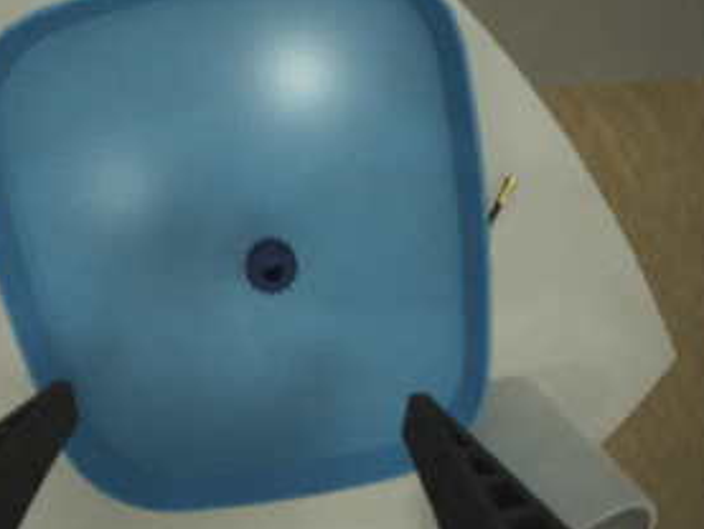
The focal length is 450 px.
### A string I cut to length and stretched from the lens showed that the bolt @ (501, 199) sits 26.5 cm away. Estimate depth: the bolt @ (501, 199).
26.5 cm.

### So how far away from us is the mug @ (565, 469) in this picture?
Approx. 21.5 cm.

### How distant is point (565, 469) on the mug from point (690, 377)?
Approx. 207.4 cm.

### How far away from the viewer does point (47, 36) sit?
Approx. 18.6 cm.

